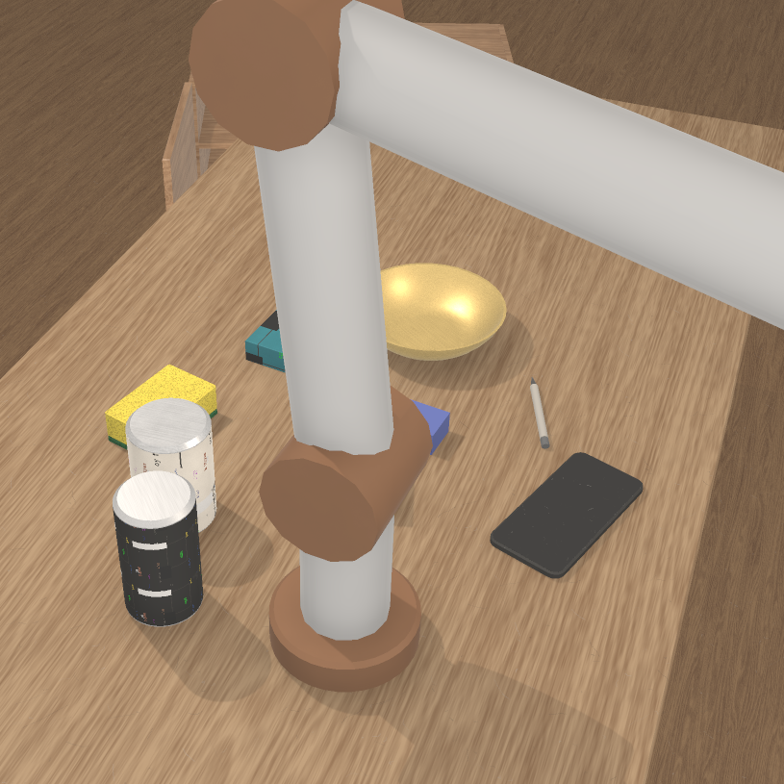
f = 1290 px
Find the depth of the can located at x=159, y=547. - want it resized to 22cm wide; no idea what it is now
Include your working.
Physical span ≈ 6.4 cm
Edge pixels: (119, 551), (199, 545)
Span in pixels = √((199 − 119)² + (551 − 545)²) = 80 px
Distance from the camera = focal length × physical span / span in pixels = 1290 × 6.4 / 80 = 103.2 cm
